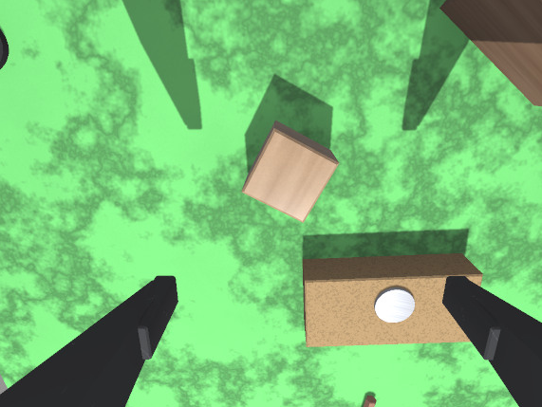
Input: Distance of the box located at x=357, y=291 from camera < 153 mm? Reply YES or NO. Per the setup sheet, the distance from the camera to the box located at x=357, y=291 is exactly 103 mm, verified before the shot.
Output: YES
